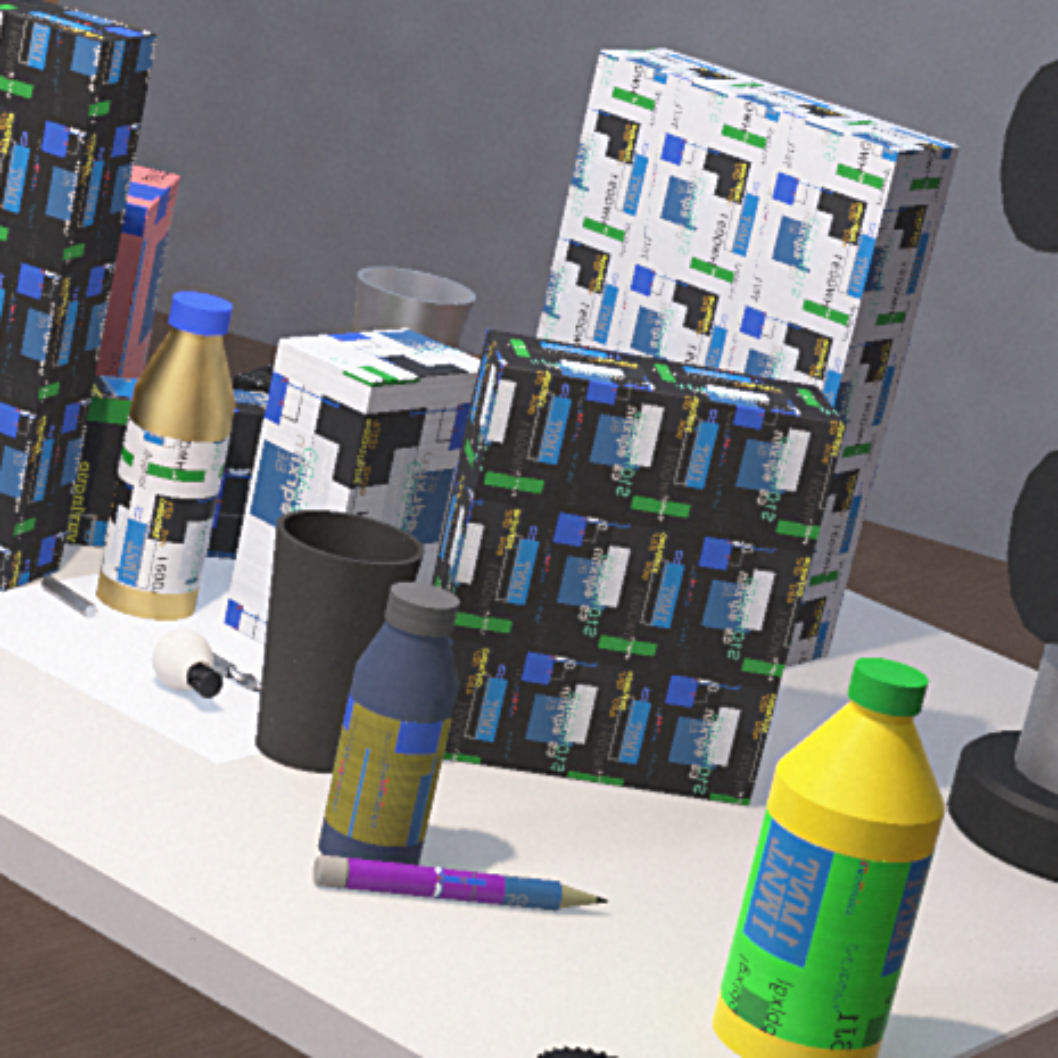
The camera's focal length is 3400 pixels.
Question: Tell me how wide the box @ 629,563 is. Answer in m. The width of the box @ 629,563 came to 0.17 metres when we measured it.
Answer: 0.17 metres

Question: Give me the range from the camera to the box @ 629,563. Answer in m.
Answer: roughly 1.58 metres

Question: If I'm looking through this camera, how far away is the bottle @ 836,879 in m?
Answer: roughly 1.33 metres

